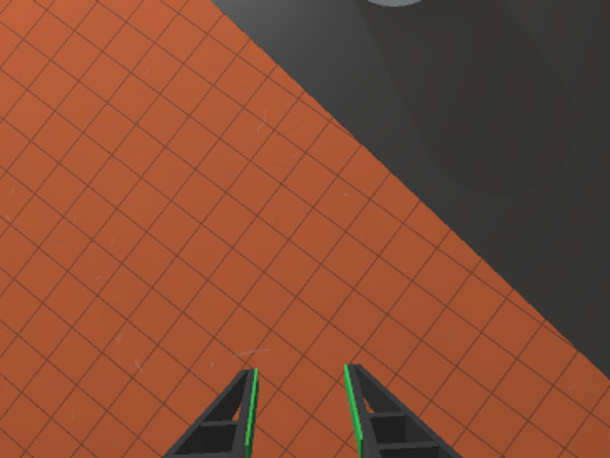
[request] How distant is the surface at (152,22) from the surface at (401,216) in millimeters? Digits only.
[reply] 252
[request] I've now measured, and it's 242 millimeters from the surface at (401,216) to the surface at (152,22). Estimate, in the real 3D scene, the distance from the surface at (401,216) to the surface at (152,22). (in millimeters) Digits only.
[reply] 242
